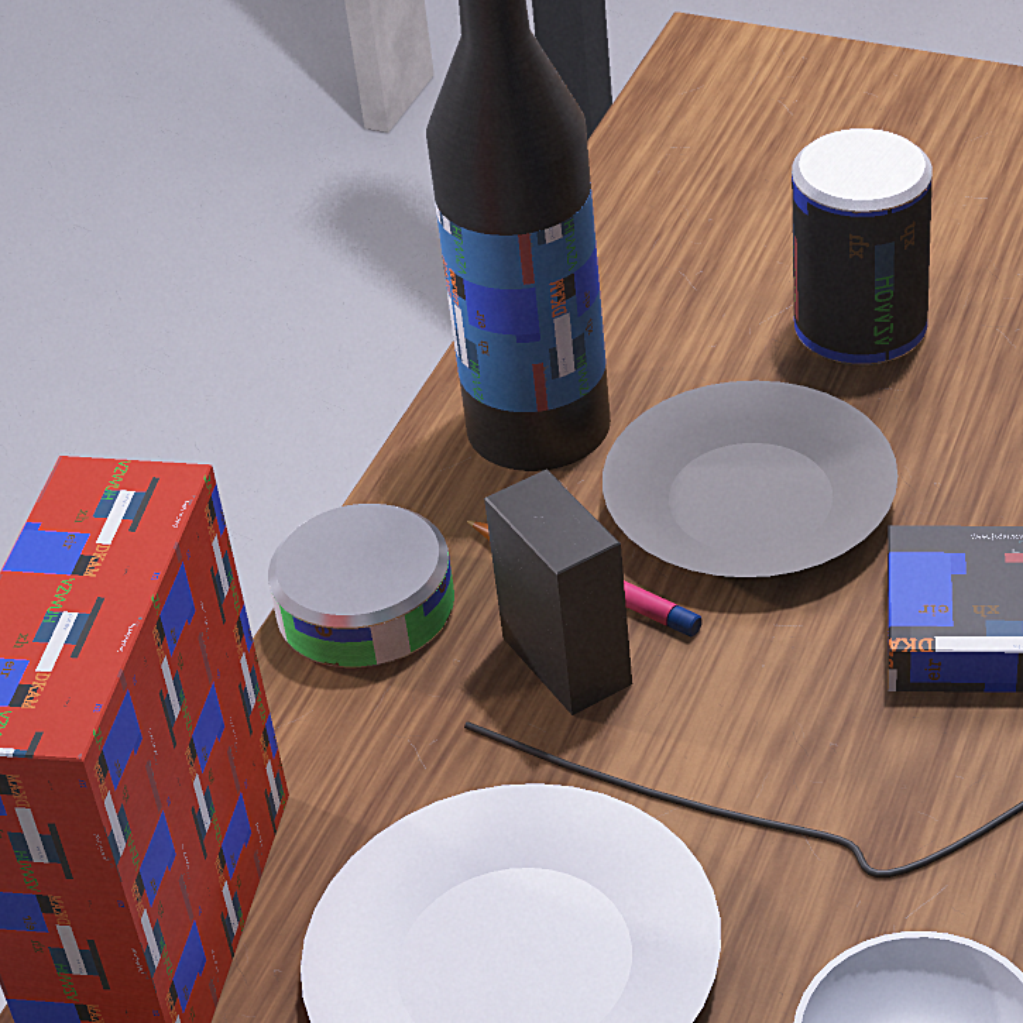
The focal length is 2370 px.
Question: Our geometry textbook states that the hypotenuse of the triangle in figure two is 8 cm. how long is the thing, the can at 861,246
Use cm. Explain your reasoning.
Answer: Depth: about 127.3 cm
Edges: (862, 129), (862, 364)
Apparent span = 364 - 129 = 235 px
Real span = depth * apparent span / focal length = 127.3 * 235 / 2370 = 12.6 cm
